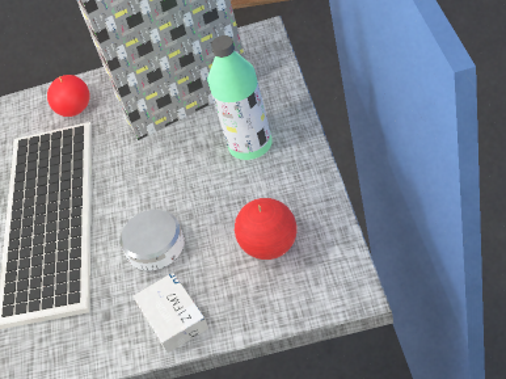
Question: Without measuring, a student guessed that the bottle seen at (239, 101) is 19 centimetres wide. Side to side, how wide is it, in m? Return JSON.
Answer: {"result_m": 0.06}

